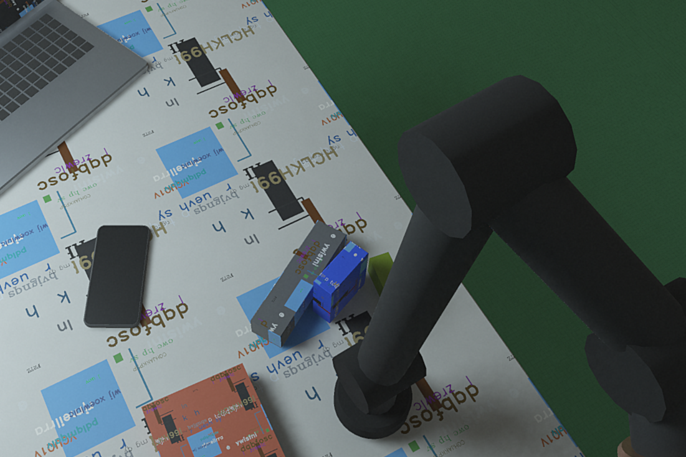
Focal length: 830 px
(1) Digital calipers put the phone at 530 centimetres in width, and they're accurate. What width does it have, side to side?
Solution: I think there's been a mix-up: it looks like 7.3 centimetres, not 530 centimetres.
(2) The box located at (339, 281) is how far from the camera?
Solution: About 100.2 centimetres.
